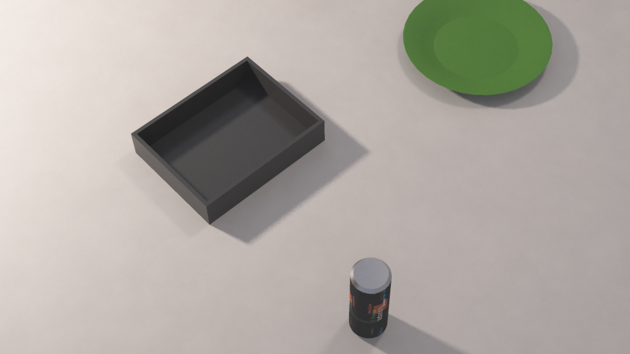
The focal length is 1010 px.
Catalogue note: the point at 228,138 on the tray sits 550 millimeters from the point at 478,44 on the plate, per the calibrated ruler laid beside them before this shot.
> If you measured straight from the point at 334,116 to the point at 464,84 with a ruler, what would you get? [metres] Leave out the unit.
0.26
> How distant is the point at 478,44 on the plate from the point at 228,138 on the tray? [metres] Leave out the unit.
0.55
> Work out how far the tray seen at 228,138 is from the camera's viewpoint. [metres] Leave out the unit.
1.92
